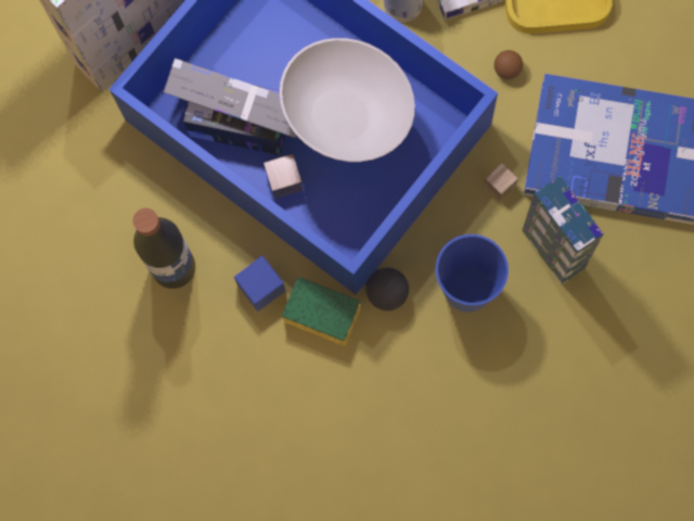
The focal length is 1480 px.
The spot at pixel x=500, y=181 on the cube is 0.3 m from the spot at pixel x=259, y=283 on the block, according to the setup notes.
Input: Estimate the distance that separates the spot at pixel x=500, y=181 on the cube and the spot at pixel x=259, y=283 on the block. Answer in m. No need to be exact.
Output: 0.3
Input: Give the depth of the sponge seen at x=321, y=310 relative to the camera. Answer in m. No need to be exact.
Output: 1.7
